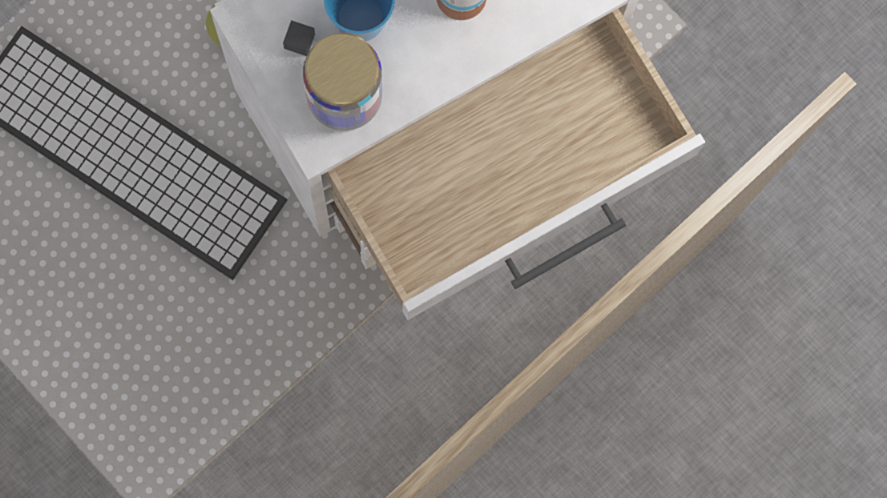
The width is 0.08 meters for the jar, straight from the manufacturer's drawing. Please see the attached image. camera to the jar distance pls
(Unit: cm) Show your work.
Physical span ≈ 8.0 cm (as stated)
Edge pixels: (304, 81), (381, 81)
Span in pixels = 381 - 304 = 77 px
Focal length ≈ 2190 px
Distance from the camera = focal length × physical span / span in pixels = 2190 × 8.0 / 77 = 227.5 cm
